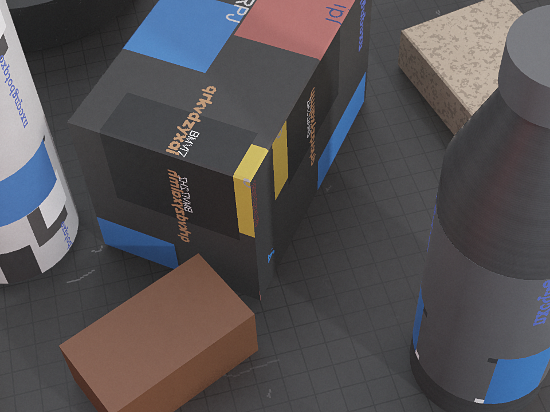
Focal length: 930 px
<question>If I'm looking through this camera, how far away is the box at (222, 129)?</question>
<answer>318 mm</answer>
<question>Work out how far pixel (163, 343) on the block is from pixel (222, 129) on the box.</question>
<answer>77 mm</answer>
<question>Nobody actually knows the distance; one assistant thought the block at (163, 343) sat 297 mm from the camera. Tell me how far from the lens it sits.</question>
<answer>325 mm</answer>
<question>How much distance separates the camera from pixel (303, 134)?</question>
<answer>347 mm</answer>
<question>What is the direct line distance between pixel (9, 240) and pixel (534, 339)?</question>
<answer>191 mm</answer>
